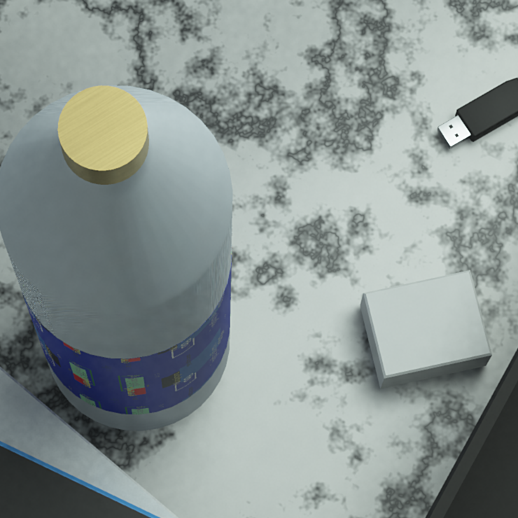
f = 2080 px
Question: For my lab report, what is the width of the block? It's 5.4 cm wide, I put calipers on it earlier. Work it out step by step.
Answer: Real span ≈ 5.4 cm (from the question)
No estimate is needed, so the answer is 5.4 cm.
